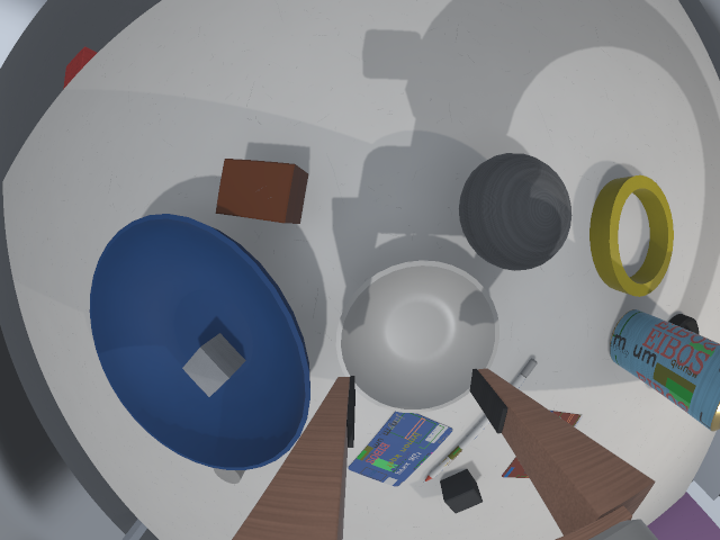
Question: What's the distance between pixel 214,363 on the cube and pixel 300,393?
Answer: 2.5 inches.

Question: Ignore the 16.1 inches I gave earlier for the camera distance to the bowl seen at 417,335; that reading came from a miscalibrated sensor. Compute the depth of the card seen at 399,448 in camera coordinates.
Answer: 8.3 inches.

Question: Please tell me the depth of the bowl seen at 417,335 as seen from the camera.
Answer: 7.5 inches.

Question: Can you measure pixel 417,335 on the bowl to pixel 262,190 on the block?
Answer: 5.3 inches.

